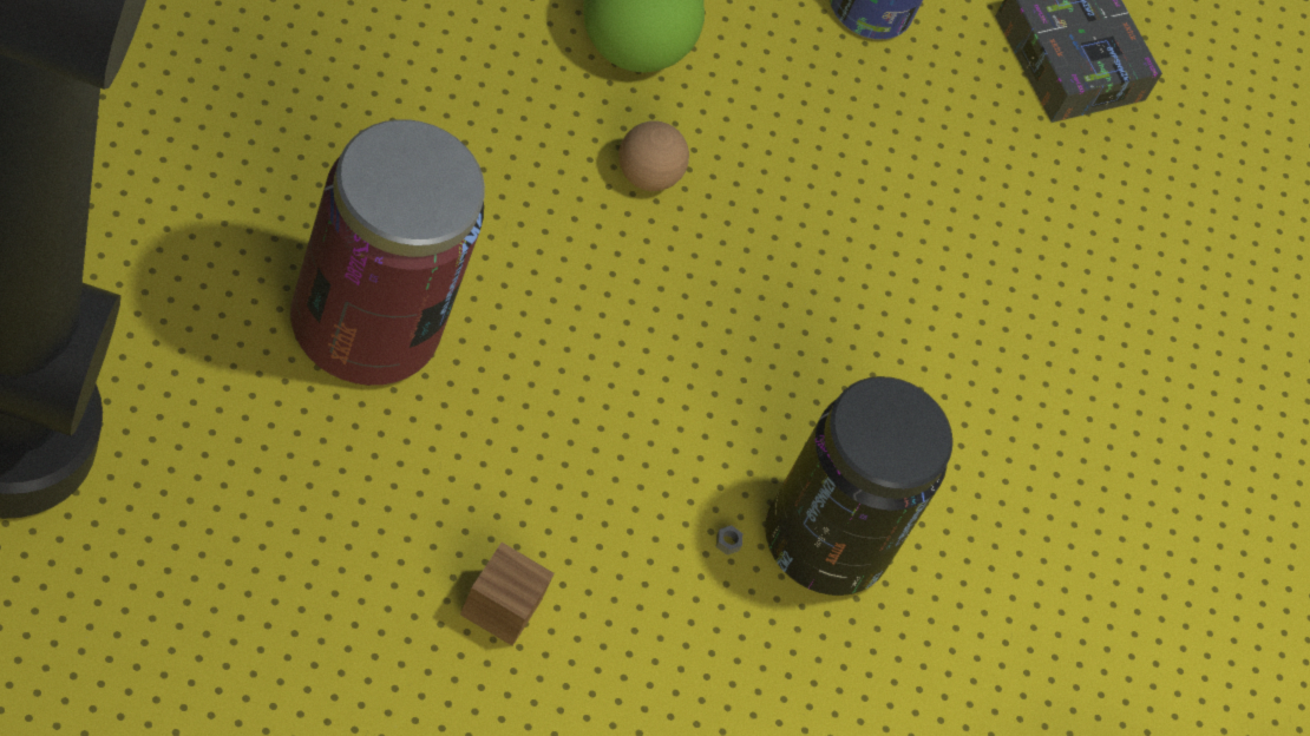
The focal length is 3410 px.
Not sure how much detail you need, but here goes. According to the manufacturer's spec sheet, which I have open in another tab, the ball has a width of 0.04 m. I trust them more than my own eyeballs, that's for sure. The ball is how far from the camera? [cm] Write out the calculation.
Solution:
True size ≈ 4.0 cm (given)
Opposite edges: (619, 155), (688, 155)
Size in the image = 688 − 619 = 69 px
Distance = focal length × true size / size in the image = 3410 × 4.0 / 69 = 197.7 cm
